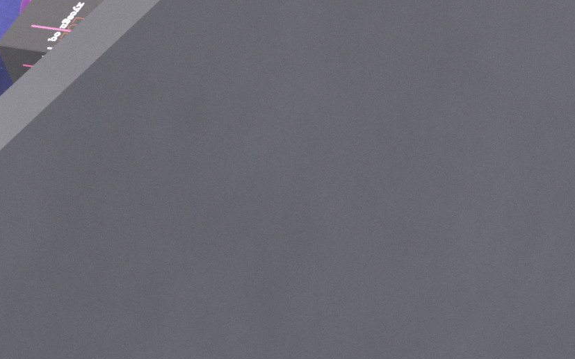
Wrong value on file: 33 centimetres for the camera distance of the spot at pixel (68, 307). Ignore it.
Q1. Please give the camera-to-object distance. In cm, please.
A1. Around 88.6 centimetres.

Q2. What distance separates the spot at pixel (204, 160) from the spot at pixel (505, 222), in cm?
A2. Around 19.4 centimetres.

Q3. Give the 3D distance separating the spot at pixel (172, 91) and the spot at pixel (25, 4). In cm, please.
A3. Around 88.5 centimetres.

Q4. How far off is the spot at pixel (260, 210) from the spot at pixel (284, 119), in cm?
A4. Around 3.5 centimetres.

